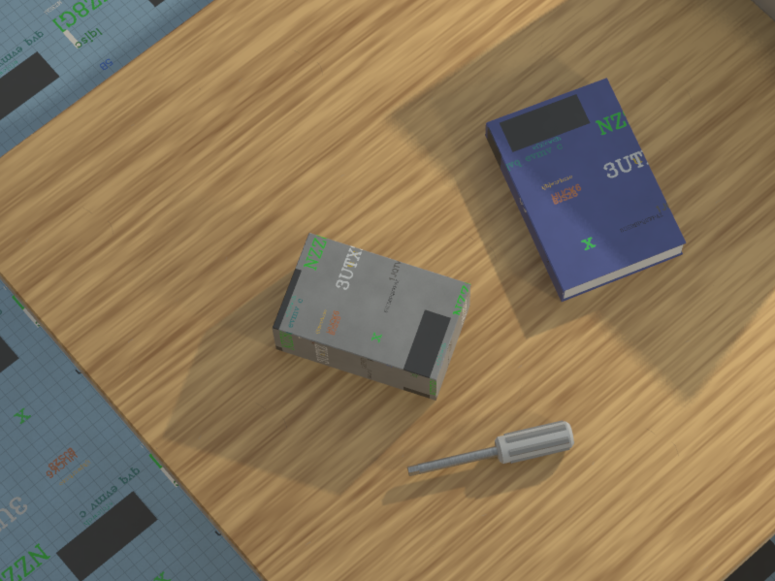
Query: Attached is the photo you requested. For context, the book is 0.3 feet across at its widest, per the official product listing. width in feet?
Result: 0.3
